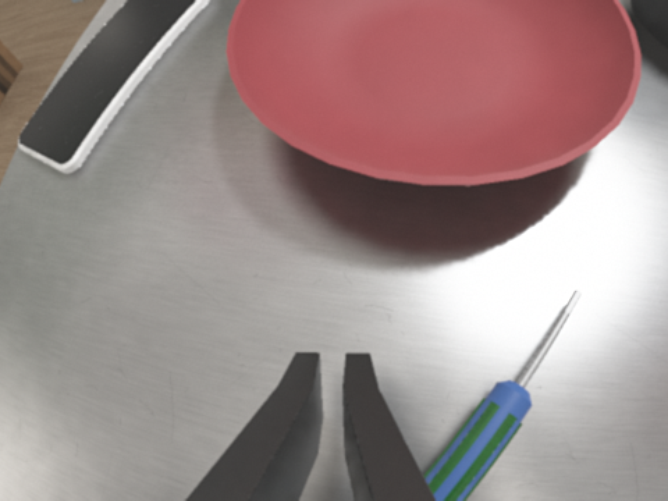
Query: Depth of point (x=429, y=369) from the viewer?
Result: 15.1 centimetres
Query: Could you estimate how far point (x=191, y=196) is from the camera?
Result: 19.4 centimetres
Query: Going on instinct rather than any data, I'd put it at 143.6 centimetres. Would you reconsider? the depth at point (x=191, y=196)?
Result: 19.4 centimetres
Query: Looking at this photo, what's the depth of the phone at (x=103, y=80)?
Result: 22.8 centimetres
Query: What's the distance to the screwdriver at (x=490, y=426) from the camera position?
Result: 12.6 centimetres
